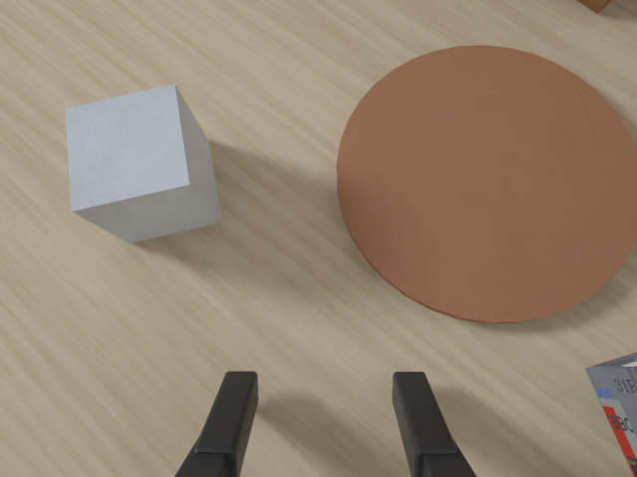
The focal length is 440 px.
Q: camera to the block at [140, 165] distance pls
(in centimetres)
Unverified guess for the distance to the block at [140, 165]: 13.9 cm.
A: 11.2 centimetres
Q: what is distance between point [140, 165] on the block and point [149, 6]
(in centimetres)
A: 8.8 centimetres
